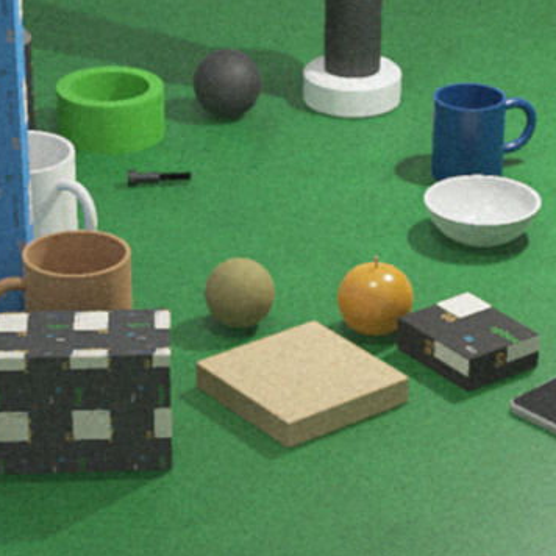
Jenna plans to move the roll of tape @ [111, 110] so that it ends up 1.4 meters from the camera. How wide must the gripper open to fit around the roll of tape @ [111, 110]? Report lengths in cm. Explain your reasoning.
Depth ≈ 223.9 cm
Opposite edges: (58, 110), (163, 110)
Size in the image = 163 - 58 = 105 px
Focal length ≈ 2370 px
True size = depth · size in the image / focal length = 223.9 · 105 / 2370 = 9.9 cm
